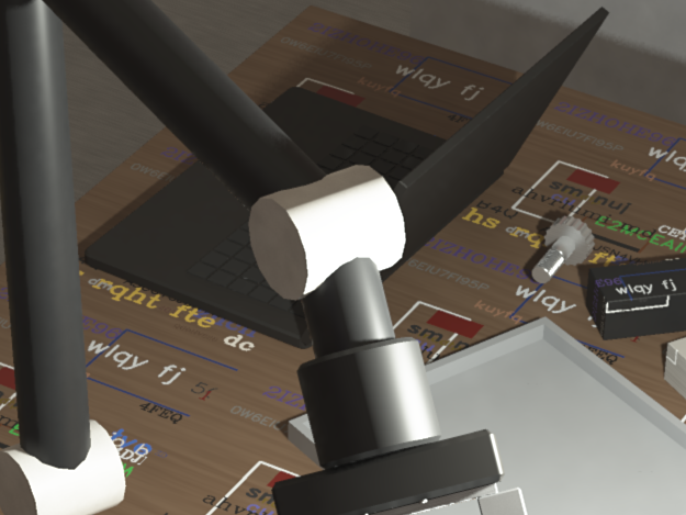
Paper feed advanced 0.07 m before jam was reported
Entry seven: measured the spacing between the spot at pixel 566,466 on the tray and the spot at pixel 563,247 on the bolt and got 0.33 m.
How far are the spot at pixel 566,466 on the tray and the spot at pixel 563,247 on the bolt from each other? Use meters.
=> 0.33
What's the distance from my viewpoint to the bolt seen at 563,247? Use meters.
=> 3.65
